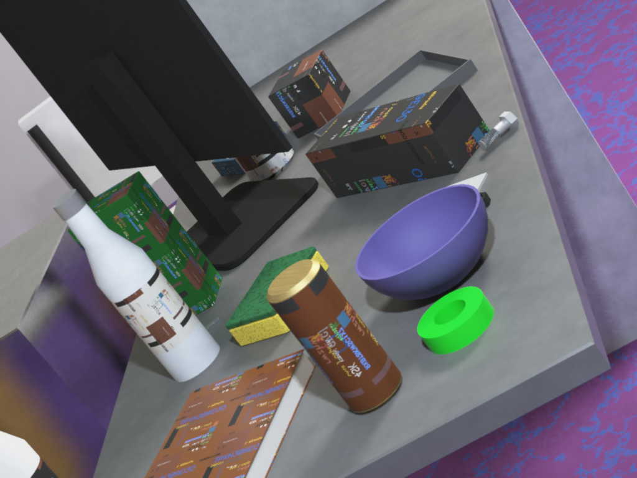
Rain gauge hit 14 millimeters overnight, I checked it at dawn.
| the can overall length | 141 millimeters |
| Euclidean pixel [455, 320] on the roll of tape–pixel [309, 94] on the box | 768 millimeters |
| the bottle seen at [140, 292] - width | 59 millimeters |
